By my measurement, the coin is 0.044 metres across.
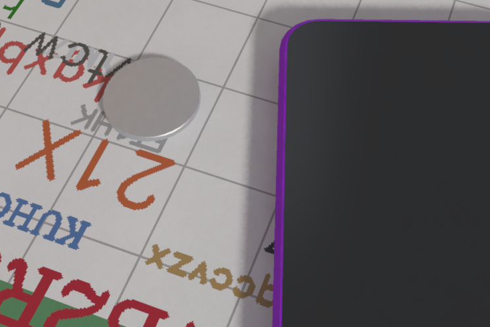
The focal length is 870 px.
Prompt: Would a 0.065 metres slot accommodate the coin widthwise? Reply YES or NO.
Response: YES.

